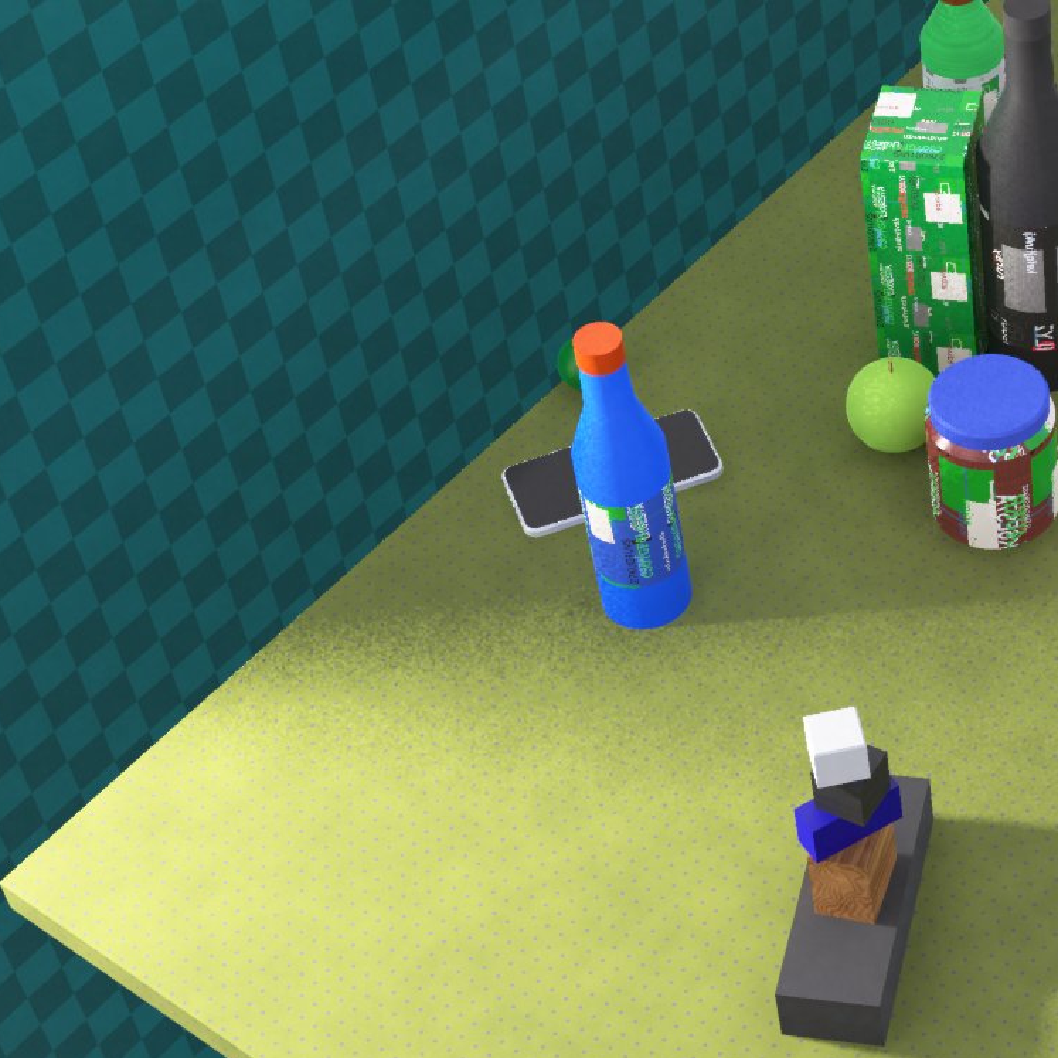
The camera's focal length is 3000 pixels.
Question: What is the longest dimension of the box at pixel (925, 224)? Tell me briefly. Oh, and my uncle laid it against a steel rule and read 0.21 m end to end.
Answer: 0.21 m.

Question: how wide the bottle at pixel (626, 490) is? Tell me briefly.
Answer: 0.06 m wide.

